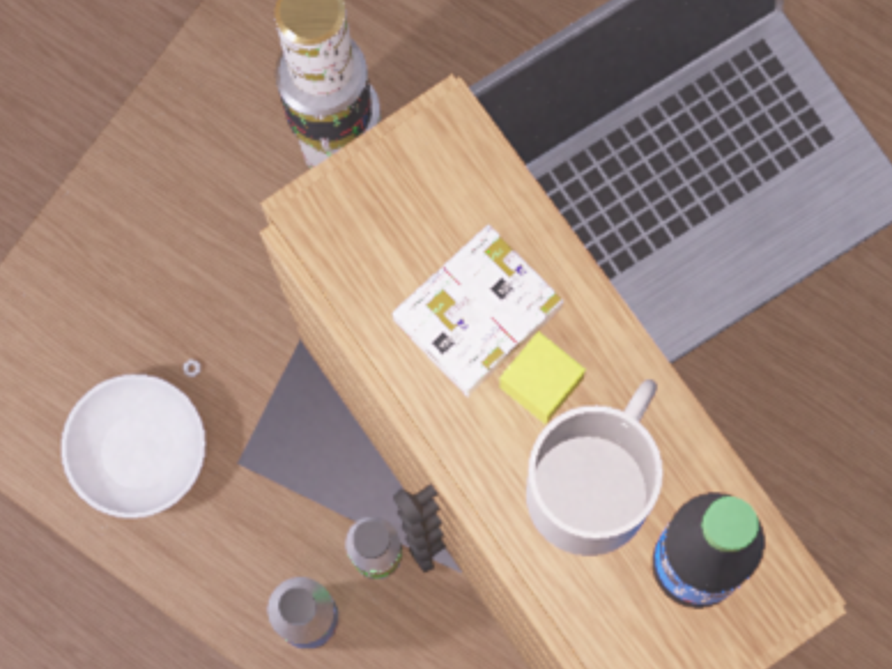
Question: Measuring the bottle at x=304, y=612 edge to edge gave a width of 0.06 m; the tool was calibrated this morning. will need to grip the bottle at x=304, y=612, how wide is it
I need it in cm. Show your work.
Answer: Physical span = 6.0 cm, as given
No estimate is needed, so the answer is 6.0 cm.
